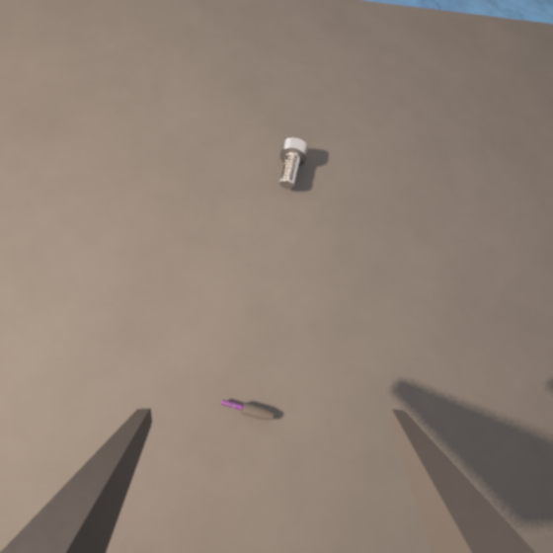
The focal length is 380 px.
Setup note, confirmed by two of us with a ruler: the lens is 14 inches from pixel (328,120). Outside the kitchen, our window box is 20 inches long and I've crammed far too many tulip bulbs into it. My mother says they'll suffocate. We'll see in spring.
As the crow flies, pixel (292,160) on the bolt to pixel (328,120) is 3 inches.
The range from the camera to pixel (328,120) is 14 inches.
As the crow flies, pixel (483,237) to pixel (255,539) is 11 inches.
